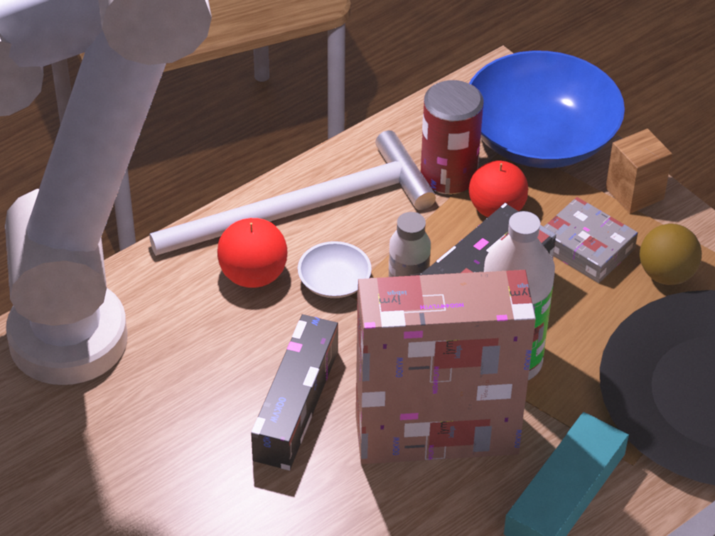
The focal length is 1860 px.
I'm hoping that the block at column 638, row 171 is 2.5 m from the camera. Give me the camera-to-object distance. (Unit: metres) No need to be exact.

2.1

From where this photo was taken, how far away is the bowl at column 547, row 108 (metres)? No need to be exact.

2.2

